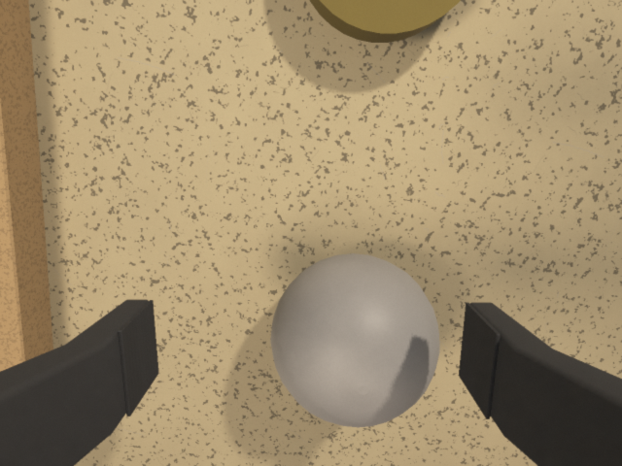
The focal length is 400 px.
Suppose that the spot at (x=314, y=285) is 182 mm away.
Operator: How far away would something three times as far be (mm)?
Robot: It works out to 546 mm.
